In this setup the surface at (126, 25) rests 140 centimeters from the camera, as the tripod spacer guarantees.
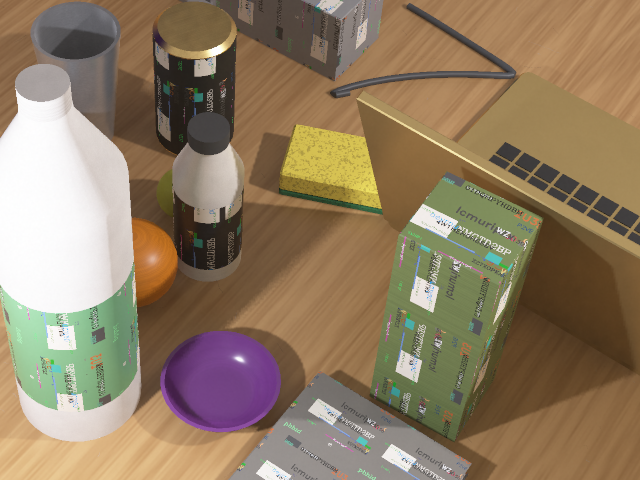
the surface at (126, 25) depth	140 centimeters
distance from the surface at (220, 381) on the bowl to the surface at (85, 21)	36.1 centimeters
